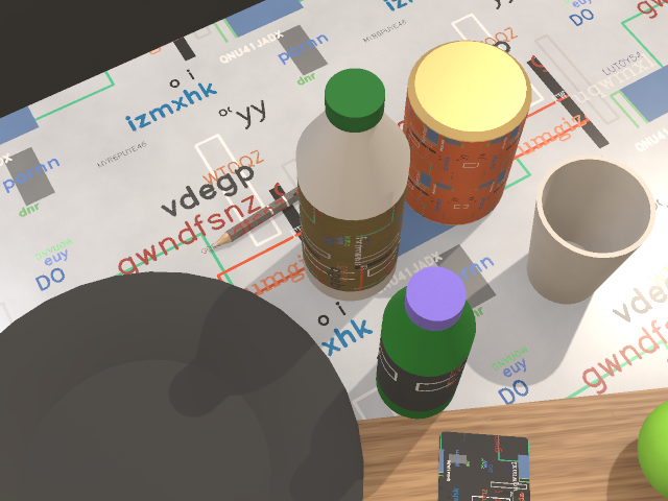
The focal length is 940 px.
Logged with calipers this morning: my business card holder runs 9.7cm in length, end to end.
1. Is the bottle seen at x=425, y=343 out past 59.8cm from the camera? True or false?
False.
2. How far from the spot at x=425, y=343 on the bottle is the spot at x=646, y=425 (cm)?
Approx. 15.1cm.
